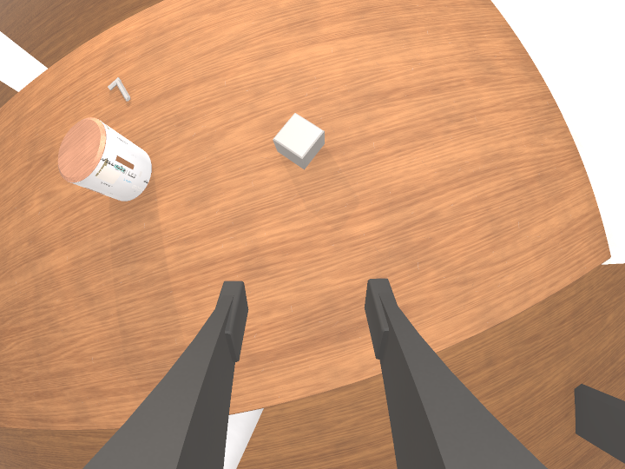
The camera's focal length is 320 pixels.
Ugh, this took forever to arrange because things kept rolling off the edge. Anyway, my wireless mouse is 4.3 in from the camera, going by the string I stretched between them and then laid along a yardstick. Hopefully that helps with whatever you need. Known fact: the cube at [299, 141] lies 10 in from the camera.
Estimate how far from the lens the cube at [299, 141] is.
10 in
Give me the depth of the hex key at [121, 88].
11.7 in
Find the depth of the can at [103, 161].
8.3 in
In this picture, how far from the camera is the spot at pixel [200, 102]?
11.6 in
